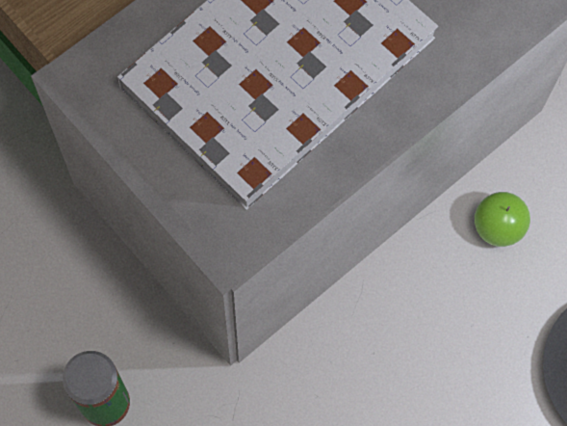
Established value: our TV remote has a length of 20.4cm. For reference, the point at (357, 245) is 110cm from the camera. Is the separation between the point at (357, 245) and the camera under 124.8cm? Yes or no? yes
